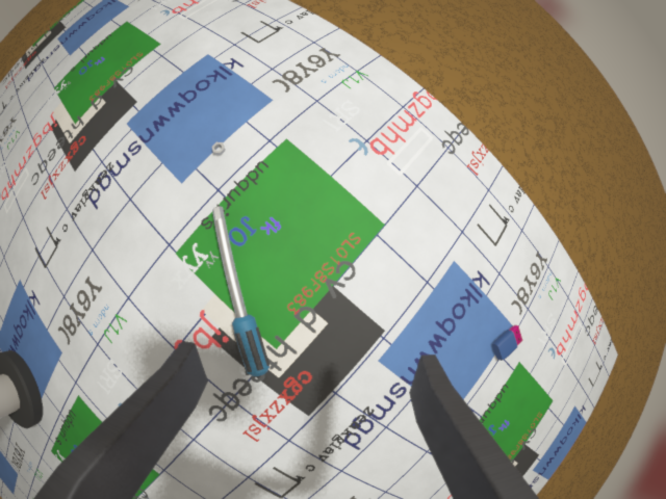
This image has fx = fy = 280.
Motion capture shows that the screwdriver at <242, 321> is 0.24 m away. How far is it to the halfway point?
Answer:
0.12 m
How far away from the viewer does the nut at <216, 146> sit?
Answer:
~0.274 m
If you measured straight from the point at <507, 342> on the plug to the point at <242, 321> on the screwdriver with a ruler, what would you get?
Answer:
~0.31 m
